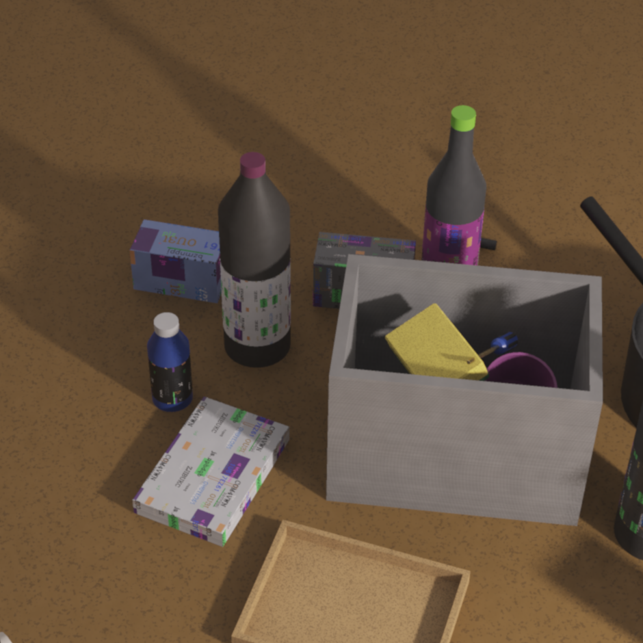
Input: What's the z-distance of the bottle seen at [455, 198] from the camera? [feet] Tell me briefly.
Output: About 6.5 ft from the camera.
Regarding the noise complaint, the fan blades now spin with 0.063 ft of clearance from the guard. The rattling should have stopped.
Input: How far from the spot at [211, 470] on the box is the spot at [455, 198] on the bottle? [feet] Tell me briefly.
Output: Looks like 1.5 ft.
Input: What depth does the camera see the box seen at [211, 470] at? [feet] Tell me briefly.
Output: About 6.2 ft.
